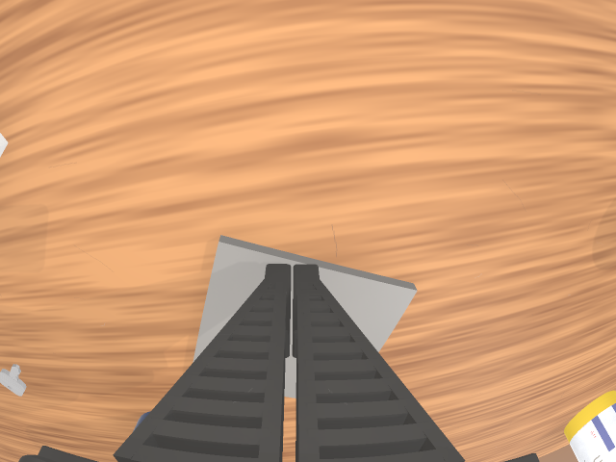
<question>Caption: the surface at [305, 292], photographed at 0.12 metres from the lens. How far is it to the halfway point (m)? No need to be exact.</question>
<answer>0.06 metres</answer>
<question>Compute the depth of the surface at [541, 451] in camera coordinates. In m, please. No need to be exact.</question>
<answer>0.32 metres</answer>
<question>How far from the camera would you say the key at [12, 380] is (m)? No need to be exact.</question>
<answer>0.2 metres</answer>
